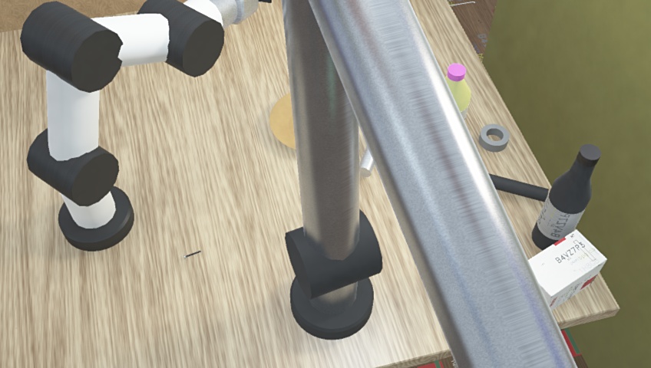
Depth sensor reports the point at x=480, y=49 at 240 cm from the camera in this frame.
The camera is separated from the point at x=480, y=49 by 240 cm.
